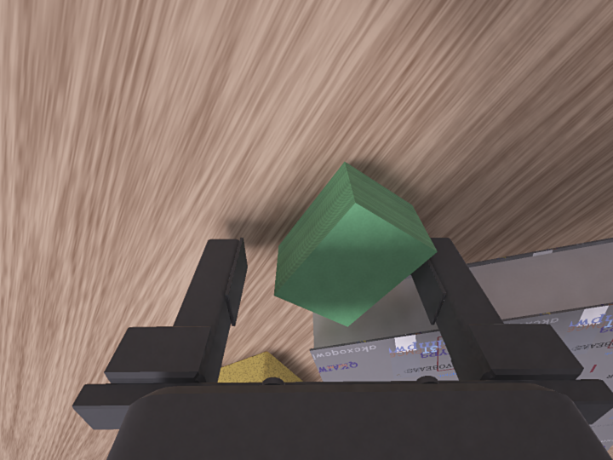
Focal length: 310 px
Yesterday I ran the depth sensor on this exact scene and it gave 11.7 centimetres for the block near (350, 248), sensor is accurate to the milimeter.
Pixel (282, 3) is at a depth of 9.9 centimetres.
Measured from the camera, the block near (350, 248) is 11.7 centimetres away.
